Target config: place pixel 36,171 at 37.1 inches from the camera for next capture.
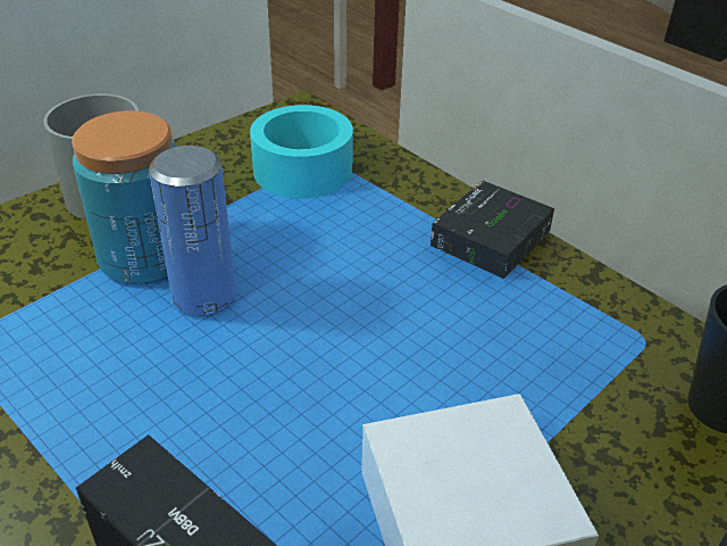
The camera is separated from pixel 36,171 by 34.2 inches.
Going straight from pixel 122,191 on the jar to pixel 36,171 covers 12.5 inches.
